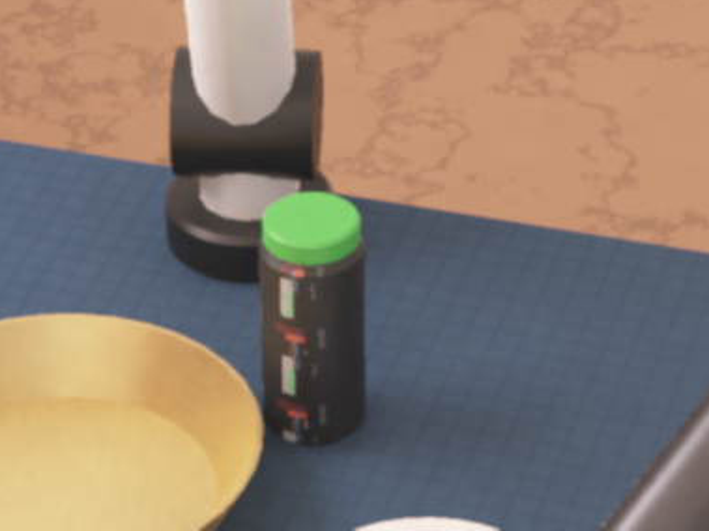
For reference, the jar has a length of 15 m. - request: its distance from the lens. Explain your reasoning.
15 m can't be right, so I'll go by the picture.
Physical size: about 15.2 cm
Endpoints: (311, 193), (311, 445)
Size in the image = 445 - 193 = 252 px
Focal length: about 3600 px
Depth = focal length * physical size / size in the image = 3600 * 15.2 / 252 = 217.1 cm
